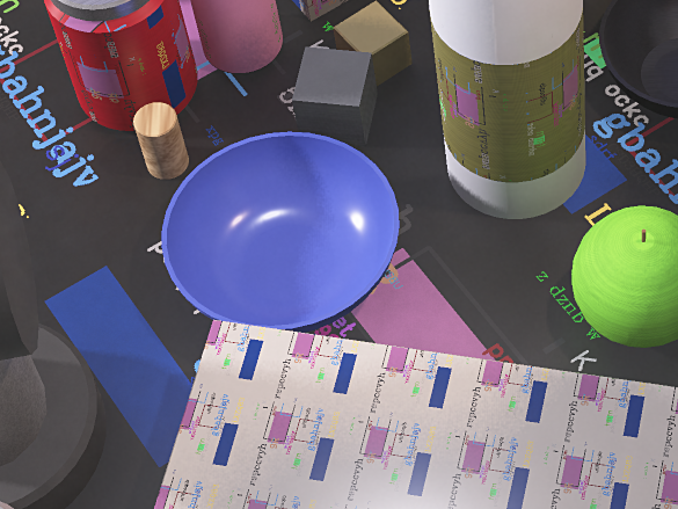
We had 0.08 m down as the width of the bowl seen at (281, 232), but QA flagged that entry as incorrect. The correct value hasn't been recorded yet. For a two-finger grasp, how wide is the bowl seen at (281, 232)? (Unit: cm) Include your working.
Depth ~ 127.2 cm
Edge pixels: (165, 212), (395, 245)
Apparent size = sqrt((395 - 165)**2 + (245 - 212)**2) = 232 px
Focal length ~ 2110 px
Physical size = depth * apparent size / focal length = 127.2 * 232 / 2110 = 14.0 cm
